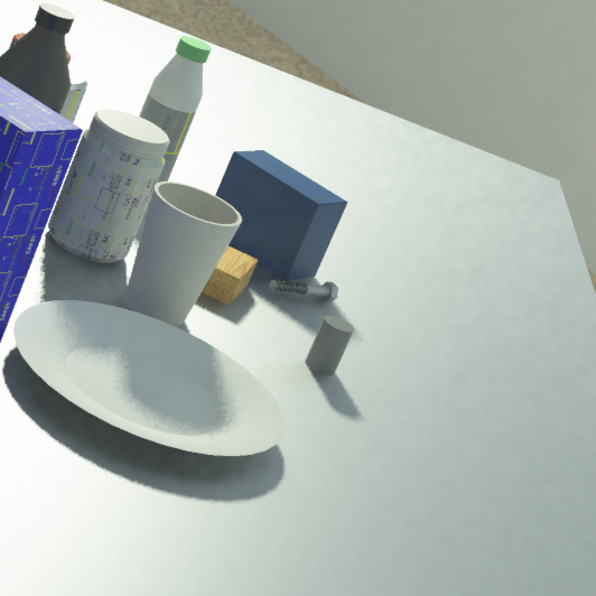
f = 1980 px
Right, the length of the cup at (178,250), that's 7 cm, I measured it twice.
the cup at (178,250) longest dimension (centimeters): 7
